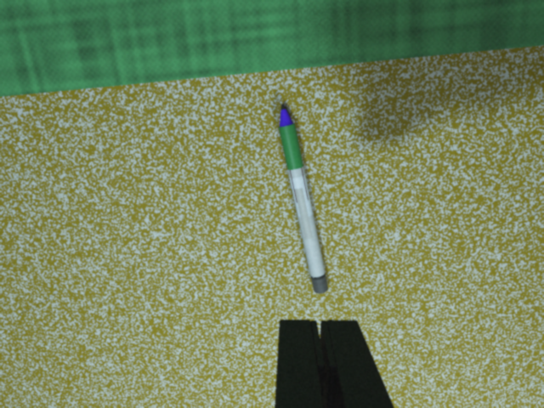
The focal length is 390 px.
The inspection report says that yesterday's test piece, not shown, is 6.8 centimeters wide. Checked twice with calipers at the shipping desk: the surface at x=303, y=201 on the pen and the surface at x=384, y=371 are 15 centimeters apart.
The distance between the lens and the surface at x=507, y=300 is 27 centimeters.
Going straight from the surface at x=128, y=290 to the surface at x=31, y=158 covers 11 centimeters.
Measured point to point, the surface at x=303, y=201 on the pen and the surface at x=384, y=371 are 15 centimeters apart.
